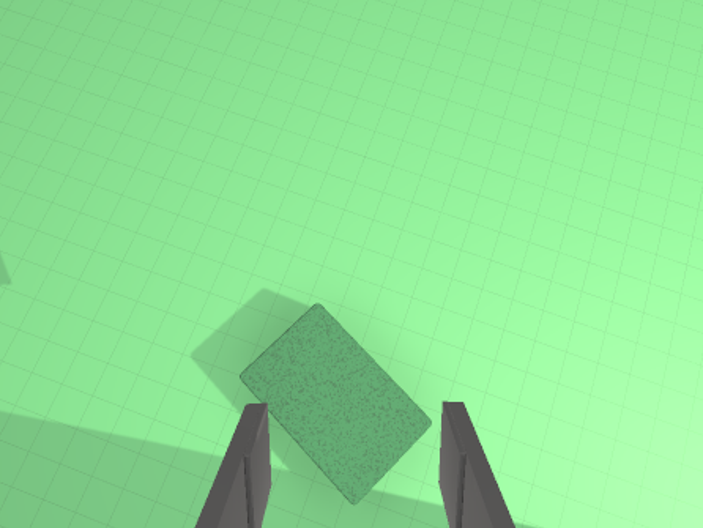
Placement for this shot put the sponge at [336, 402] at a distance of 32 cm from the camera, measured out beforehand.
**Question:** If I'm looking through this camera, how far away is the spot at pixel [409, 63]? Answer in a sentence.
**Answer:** The range from the camera to the spot at pixel [409, 63] is 42.9 cm.

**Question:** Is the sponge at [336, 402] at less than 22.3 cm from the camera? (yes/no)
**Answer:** no

